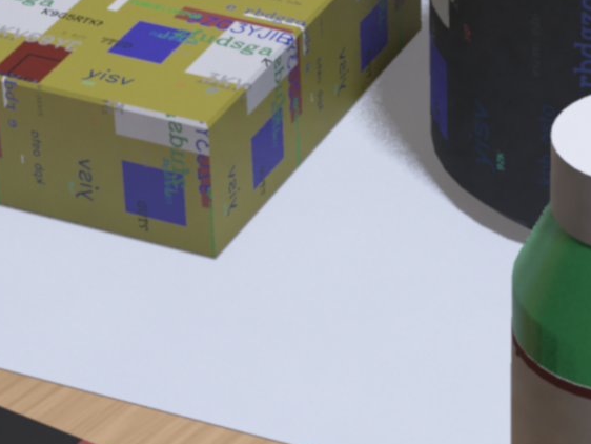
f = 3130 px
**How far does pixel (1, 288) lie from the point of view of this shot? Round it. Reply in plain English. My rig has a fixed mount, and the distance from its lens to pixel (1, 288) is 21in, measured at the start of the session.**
No need to estimate: it's 21in.

